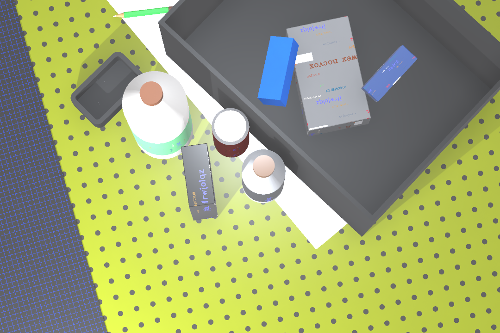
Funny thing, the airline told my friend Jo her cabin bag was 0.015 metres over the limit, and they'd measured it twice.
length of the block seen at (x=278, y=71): 0.1 metres
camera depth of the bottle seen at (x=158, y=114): 2.21 metres
